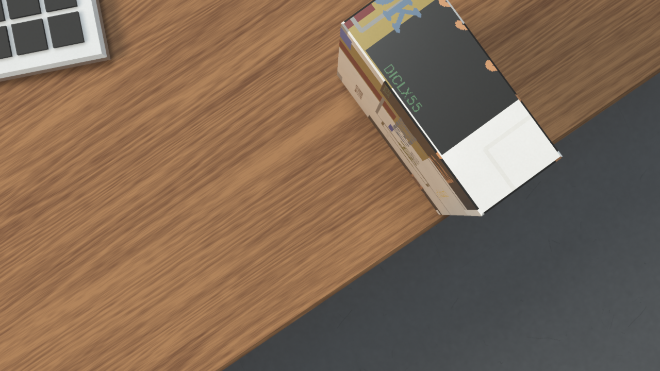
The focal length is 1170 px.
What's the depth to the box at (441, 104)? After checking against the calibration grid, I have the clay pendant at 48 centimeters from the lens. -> It's roughly 44.6 centimeters from the lens.
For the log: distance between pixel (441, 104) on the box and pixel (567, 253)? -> It's about 102.4 centimeters.
